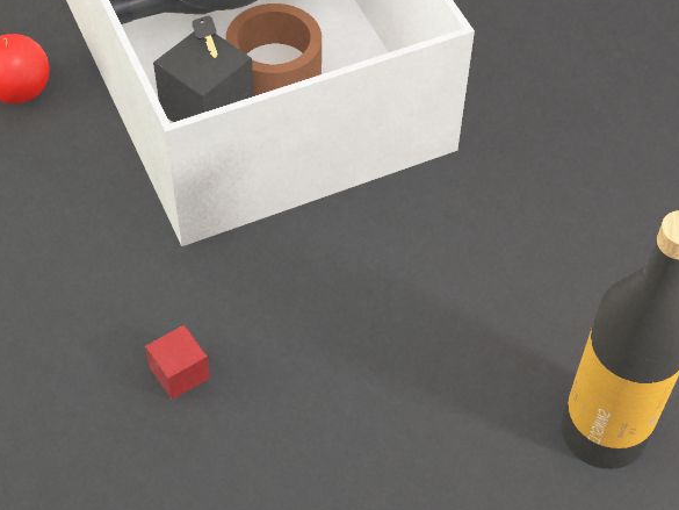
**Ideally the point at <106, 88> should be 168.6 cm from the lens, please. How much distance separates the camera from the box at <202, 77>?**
about 127.5 cm

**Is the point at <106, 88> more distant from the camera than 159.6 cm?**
no

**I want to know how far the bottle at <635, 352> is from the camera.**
about 97.6 cm

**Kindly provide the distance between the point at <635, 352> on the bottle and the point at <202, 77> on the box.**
about 52.7 cm

